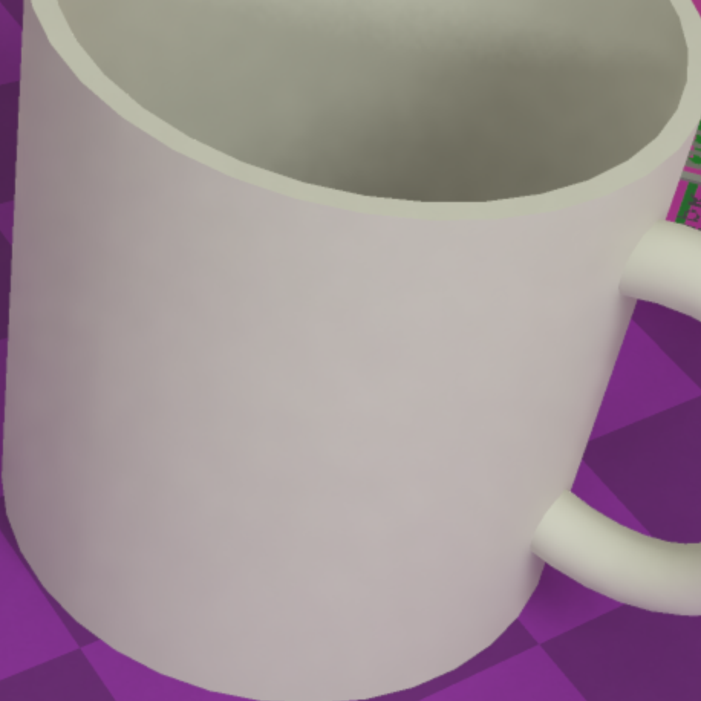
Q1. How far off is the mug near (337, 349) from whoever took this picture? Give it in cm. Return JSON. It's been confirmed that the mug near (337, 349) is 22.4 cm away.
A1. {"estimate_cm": 22.4}

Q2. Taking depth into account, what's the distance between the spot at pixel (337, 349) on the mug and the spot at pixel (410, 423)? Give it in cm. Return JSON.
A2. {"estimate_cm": 1.6}

